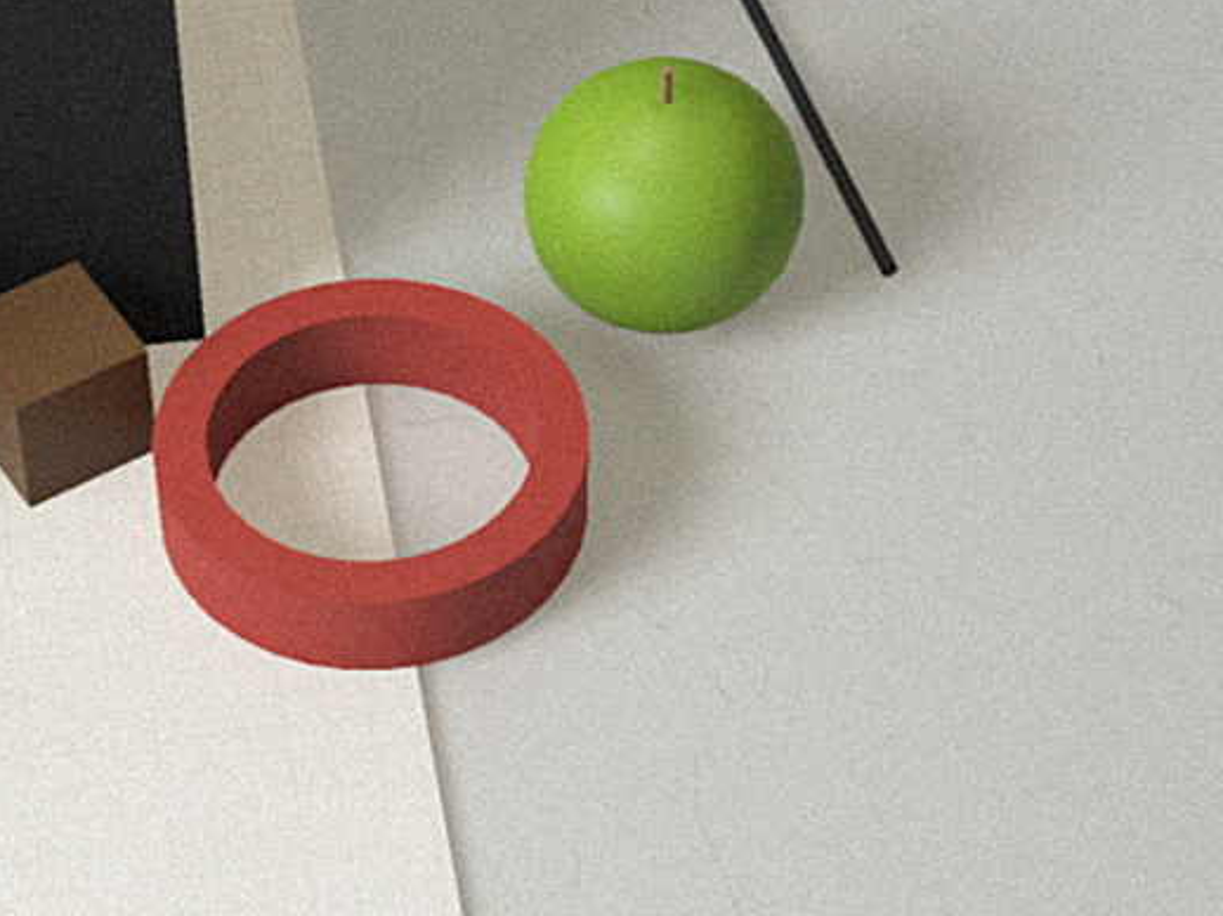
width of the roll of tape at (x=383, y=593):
98 mm.
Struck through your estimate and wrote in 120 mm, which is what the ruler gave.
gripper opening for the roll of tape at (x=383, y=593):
120 mm.
